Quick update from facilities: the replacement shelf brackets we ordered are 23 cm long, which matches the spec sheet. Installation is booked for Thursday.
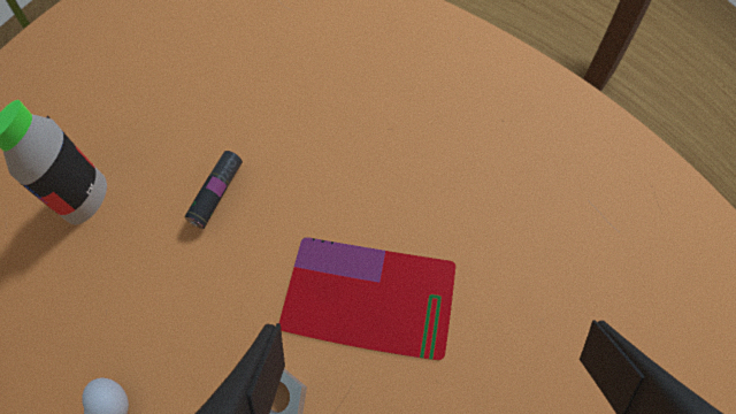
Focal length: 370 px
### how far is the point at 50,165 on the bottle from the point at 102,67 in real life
~20 cm.

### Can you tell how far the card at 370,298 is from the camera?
~18.6 cm.

